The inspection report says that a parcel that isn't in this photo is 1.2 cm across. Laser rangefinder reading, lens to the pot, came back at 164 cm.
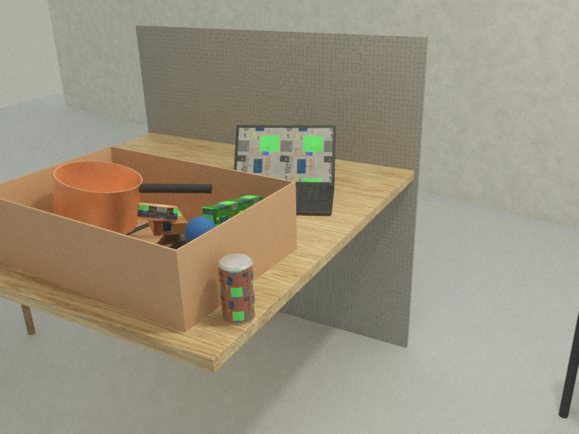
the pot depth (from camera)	164 cm.
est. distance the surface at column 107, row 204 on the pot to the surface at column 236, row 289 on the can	52 cm.
